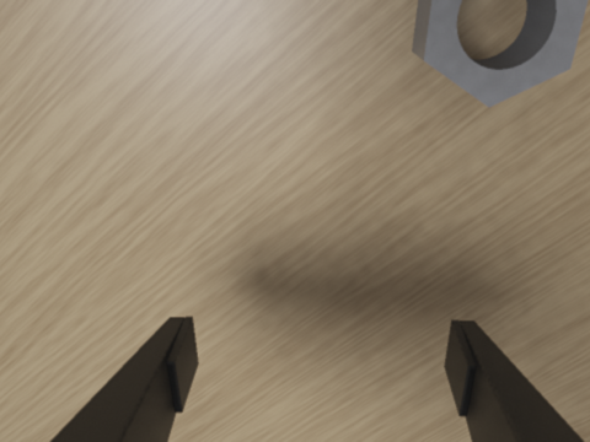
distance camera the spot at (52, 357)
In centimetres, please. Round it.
20 centimeters.
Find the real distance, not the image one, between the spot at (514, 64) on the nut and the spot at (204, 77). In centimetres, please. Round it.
9 centimeters.
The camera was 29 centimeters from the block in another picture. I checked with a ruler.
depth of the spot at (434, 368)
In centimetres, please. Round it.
20 centimeters.
